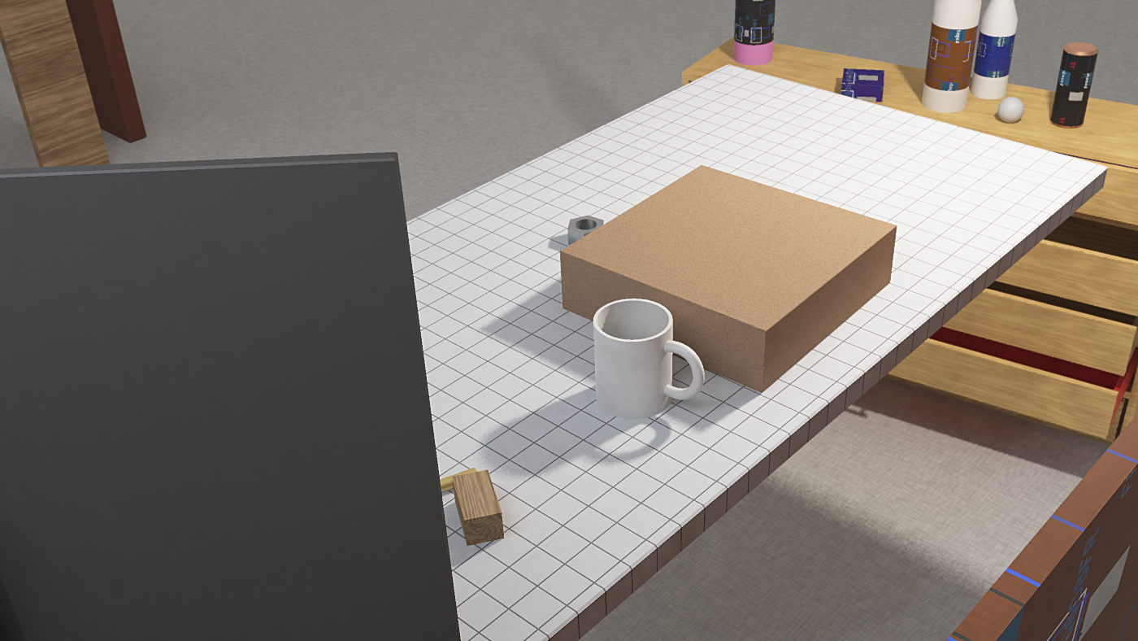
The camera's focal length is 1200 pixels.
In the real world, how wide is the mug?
~9cm
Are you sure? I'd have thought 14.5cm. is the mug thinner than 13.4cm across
yes
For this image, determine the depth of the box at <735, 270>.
~115.3cm
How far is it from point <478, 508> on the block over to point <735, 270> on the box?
~36.6cm
